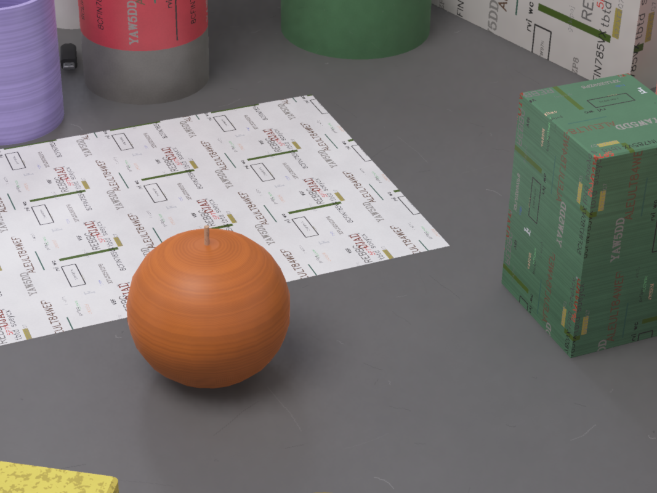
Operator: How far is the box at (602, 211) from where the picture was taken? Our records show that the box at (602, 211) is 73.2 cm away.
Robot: 73.2 cm
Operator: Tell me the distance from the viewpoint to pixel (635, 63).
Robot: About 102.2 cm
